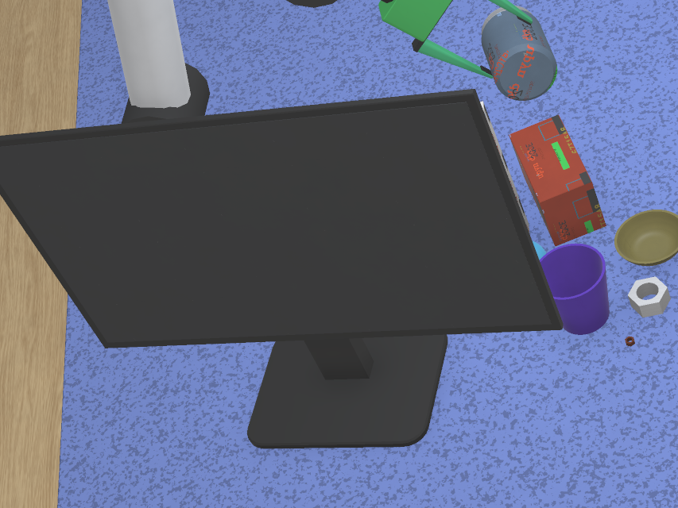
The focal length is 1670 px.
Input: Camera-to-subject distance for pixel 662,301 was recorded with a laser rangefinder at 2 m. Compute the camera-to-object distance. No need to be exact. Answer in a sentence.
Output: Relative to the camera, pixel 662,301 sits at a depth of 2 m.
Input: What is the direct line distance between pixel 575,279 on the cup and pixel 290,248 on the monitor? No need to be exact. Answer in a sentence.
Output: A string stretched from pixel 575,279 on the cup to pixel 290,248 on the monitor would measure 0.4 m.
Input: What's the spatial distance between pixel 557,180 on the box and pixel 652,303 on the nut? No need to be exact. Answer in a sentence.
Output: The vector from pixel 557,180 on the box to pixel 652,303 on the nut has a length of 0.2 m.
